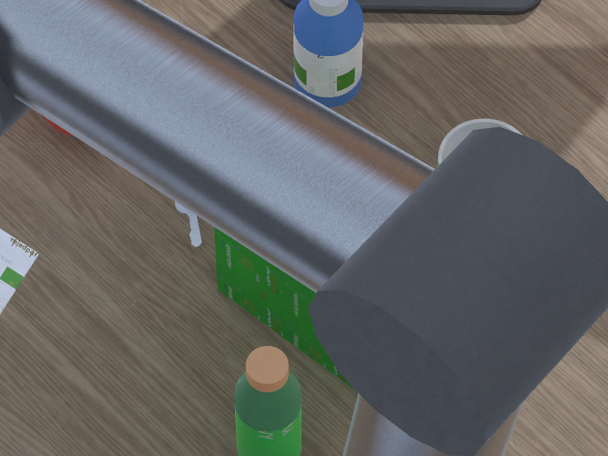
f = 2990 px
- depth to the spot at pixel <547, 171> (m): 1.42
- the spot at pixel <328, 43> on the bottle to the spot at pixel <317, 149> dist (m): 0.81
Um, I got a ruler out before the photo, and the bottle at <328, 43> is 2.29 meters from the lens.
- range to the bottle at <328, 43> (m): 2.29
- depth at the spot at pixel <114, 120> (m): 1.6
